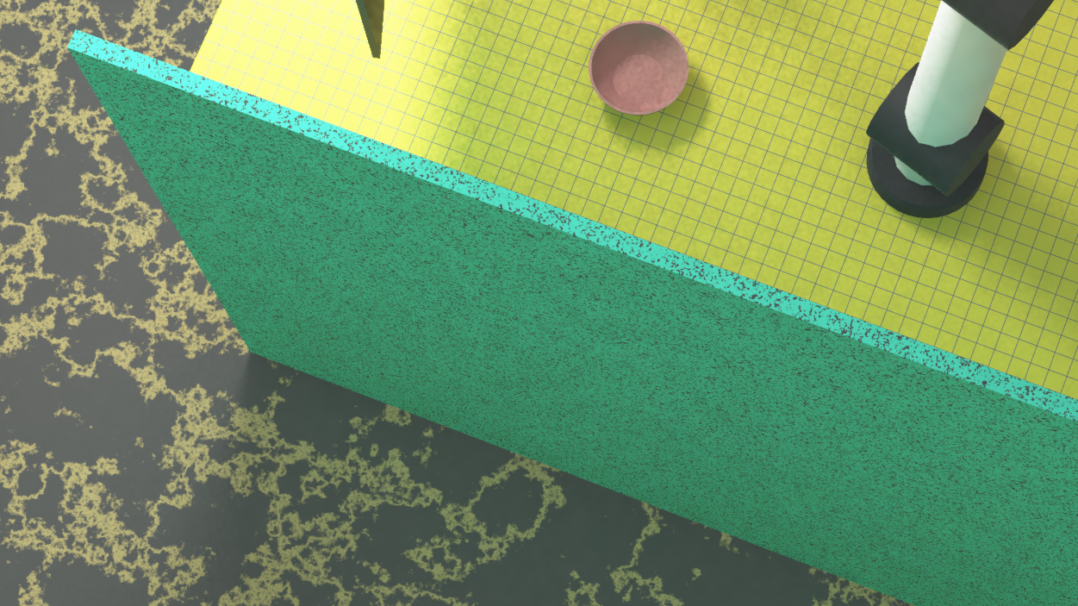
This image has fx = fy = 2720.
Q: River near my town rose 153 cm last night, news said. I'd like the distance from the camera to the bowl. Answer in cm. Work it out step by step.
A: True size ≈ 11.0 cm
Edges: (588, 68), (688, 68)
Size in the image = 688 − 588 = 100 px
Distance = focal length × true size ÷ size in the image = 2720 × 11.0 ÷ 100 = 299.2 cm
